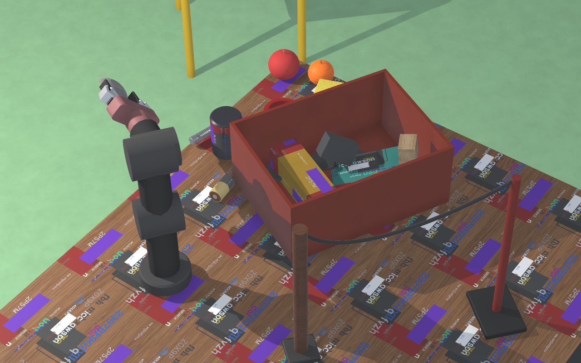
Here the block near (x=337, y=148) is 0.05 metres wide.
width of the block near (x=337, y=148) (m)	0.05
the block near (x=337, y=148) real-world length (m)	0.07
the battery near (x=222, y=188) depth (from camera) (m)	2.55
